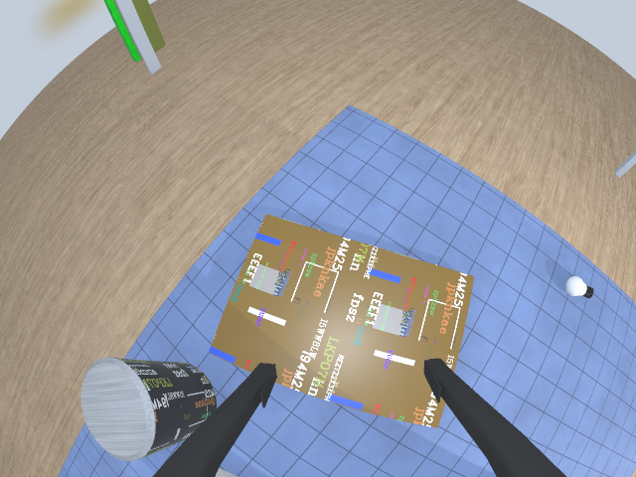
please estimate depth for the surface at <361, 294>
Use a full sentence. The camera sees the surface at <361, 294> at a depth of 24.9 centimeters.
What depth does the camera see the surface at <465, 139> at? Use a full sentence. Measured from the camera, the surface at <465, 139> is 127.9 centimeters away.
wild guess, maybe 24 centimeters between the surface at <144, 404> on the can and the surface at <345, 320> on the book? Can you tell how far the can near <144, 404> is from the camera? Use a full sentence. Along the camera's viewing axis, the can near <144, 404> is 14.1 centimeters out.
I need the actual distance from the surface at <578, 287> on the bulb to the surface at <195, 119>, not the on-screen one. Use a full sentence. The distance from the surface at <578, 287> on the bulb to the surface at <195, 119> is 174.5 centimeters.
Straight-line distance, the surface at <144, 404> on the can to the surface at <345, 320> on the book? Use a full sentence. As the crow flies, the surface at <144, 404> on the can to the surface at <345, 320> on the book is 17.1 centimeters.
